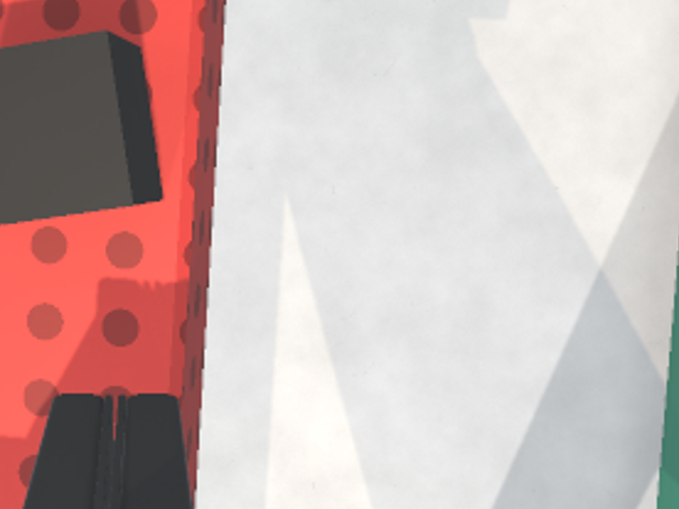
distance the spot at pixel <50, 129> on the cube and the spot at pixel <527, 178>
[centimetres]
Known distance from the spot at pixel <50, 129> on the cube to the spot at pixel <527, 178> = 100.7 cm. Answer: 100.7 cm.
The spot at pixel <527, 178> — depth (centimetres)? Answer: ~118.6 cm.
